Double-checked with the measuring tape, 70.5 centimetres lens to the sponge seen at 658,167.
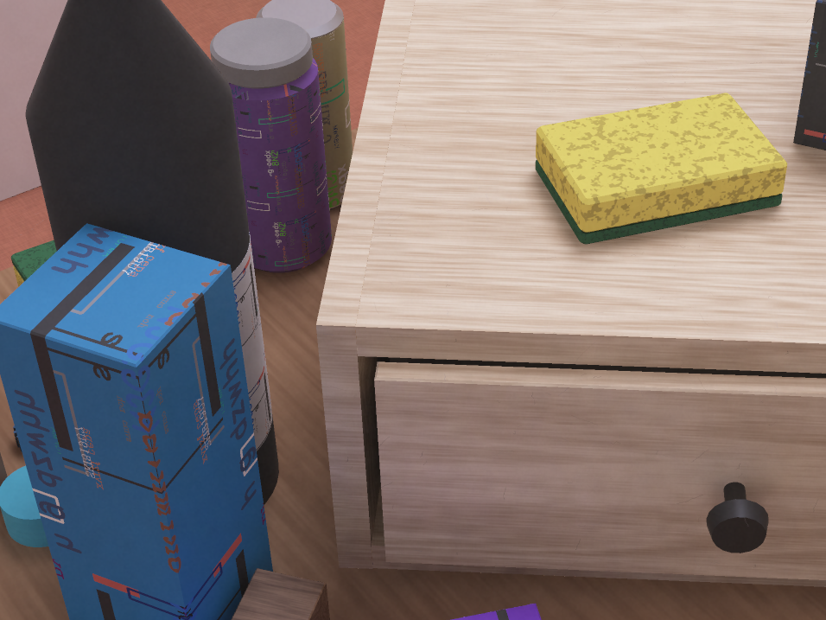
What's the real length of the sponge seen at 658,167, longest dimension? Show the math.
Distance from the camera = 70.5 cm (as stated)
Endpoints: (547, 188), (772, 147)
Size in pixels = √((772 - 547)² + (188 - 147)²) = 229 px
Focal length ≈ 1520 px
Real size = distance from the camera × size in pixels / focal length = 70.5 × 229 / 1520 = 10.6 cm
